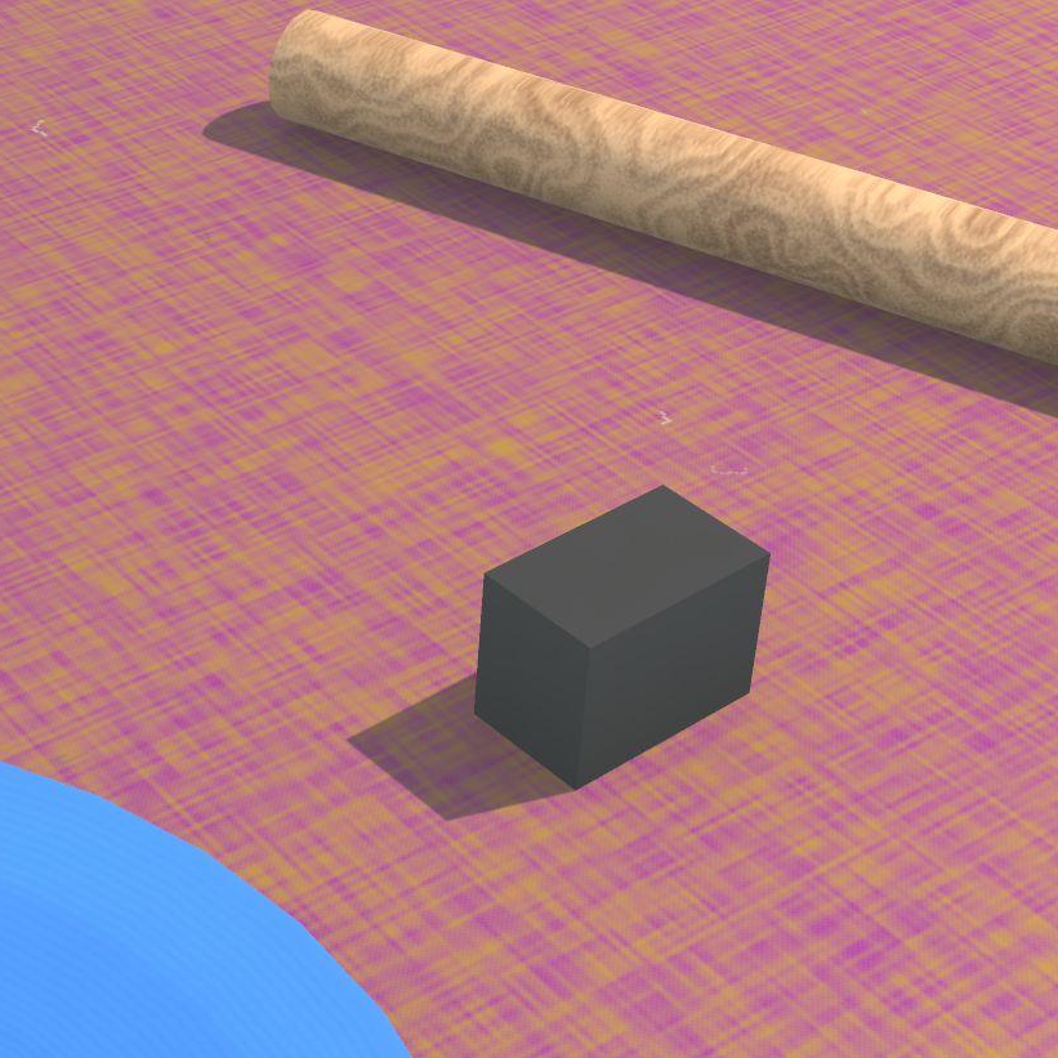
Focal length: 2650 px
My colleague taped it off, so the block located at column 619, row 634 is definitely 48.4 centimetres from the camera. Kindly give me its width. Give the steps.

Depth = 48.4 cm, as given
Opposite edges: (566, 533), (678, 733)
Apparent size = sqrt((678 - 566)^2 + (733 - 533)^2) = 229 px
Actual size = depth * apparent size / focal length = 48.4 * 229 / 2650 = 4.2 cm
